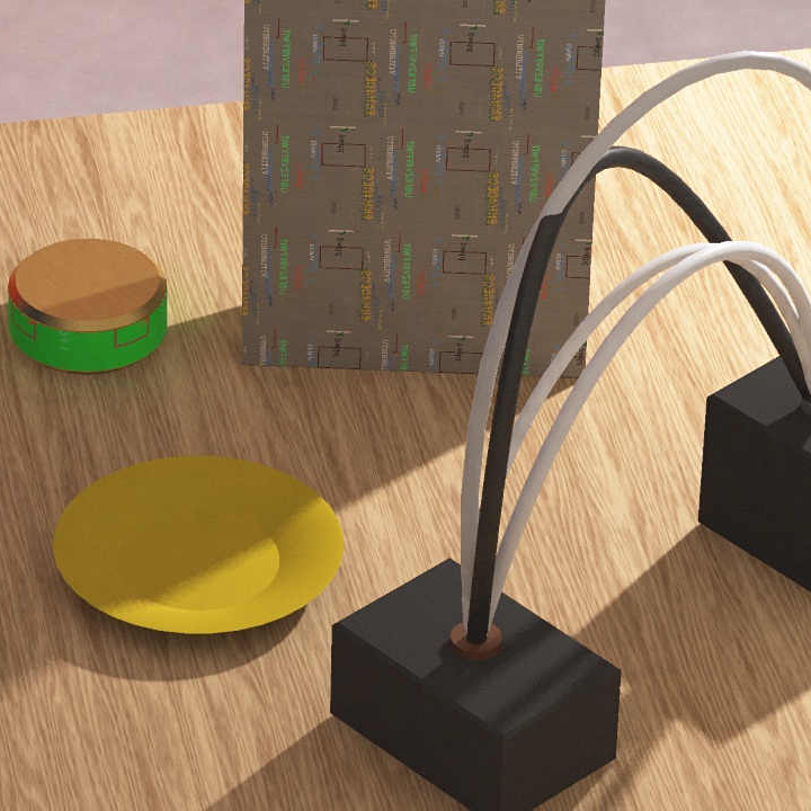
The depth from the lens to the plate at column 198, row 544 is 8.8 ft.
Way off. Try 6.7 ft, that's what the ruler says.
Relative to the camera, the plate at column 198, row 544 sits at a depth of 6.7 ft.
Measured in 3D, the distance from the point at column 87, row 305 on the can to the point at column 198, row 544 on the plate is 0.4 ft.
